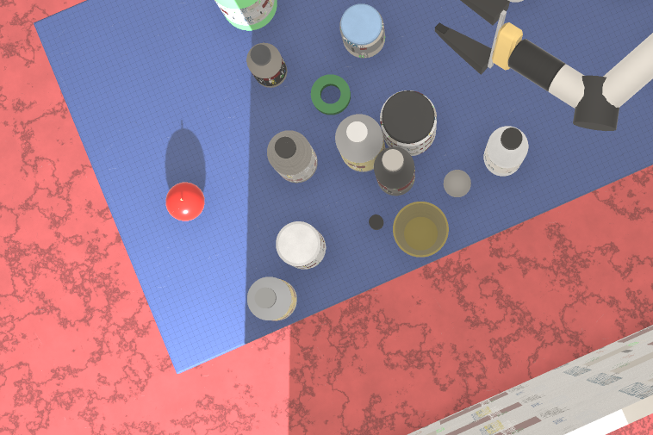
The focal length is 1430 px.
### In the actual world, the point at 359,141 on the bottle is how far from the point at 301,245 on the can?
0.19 m

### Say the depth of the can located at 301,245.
2.09 m

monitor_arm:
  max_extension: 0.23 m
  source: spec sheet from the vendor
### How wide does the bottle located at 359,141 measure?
0.07 m

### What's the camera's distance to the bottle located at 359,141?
2.02 m

